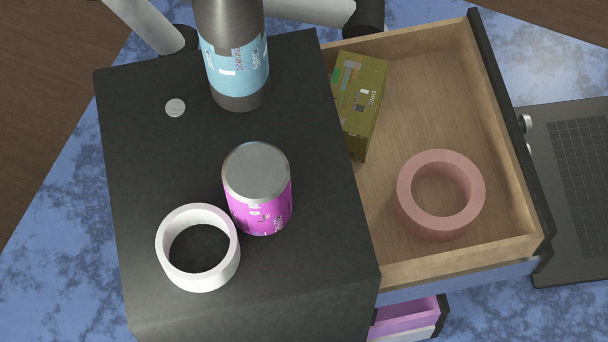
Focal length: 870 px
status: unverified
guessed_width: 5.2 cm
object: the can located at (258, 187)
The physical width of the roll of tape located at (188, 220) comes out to 9.1 cm.
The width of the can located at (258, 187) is 7 cm.
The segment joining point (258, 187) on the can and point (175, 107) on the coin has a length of 22 cm.
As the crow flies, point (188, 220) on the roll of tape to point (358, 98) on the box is 27.1 cm.
